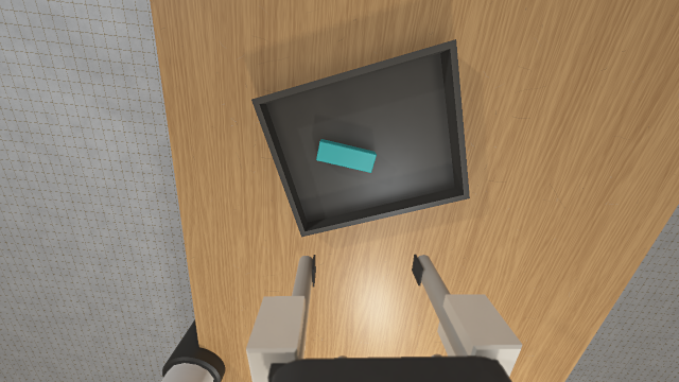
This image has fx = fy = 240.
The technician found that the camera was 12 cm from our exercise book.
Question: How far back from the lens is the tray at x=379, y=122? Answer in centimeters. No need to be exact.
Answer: 26 cm.

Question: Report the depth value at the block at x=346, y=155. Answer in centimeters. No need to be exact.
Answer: 25 cm.

